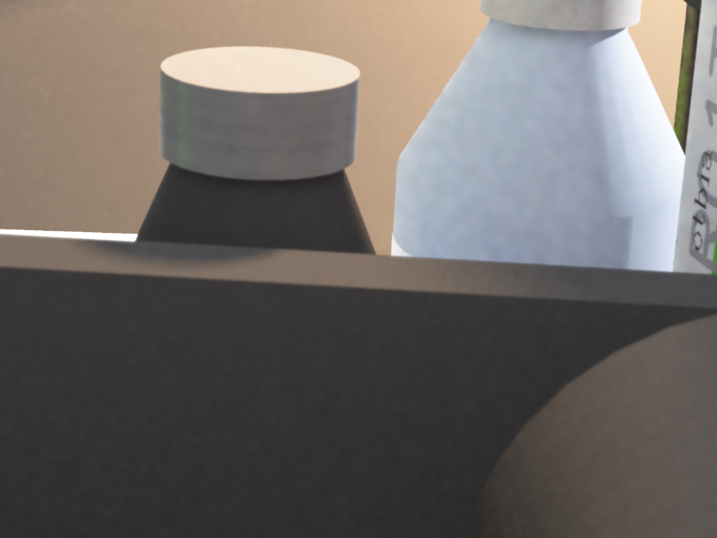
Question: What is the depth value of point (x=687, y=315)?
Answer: ~25 cm.

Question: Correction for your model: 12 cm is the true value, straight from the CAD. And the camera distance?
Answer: 12 cm.

